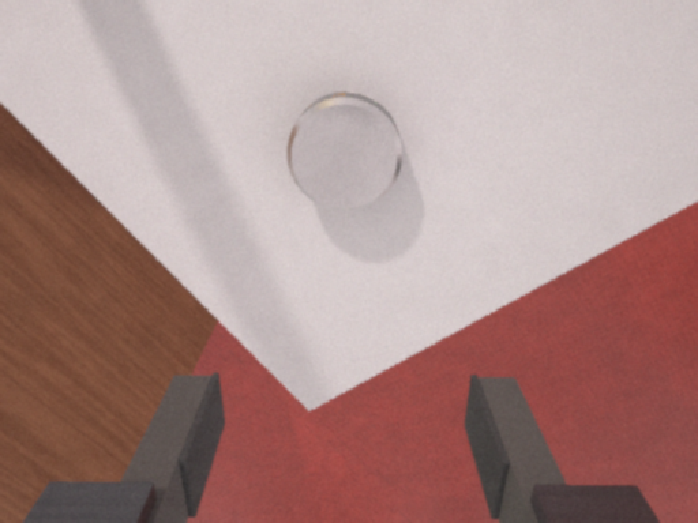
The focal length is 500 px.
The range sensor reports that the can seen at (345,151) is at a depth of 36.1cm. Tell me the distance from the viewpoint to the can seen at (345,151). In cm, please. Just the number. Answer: 36.1
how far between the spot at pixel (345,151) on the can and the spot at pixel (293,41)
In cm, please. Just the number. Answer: 8.8
